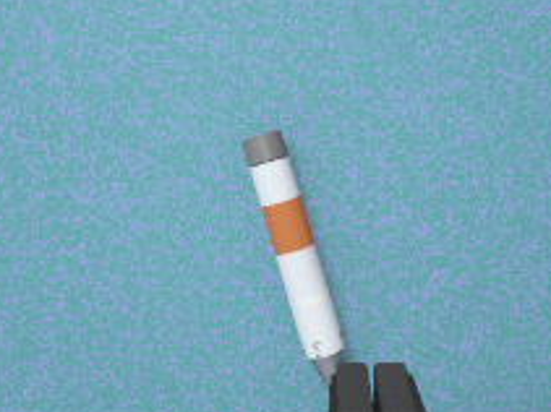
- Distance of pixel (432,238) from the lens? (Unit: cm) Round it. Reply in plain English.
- The camera is separated from pixel (432,238) by 23 centimetres.
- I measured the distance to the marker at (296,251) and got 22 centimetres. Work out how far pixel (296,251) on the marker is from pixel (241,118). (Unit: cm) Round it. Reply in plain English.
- A straight line from pixel (296,251) on the marker to pixel (241,118) would be 6 centimetres long.
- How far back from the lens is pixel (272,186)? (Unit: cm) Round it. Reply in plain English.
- The distance between the lens and pixel (272,186) is 22 centimetres.
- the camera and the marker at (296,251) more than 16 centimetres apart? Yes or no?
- Yes
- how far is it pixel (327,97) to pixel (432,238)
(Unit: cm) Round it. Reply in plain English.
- Measured in 3D, the distance from pixel (327,97) to pixel (432,238) is 7 centimetres.
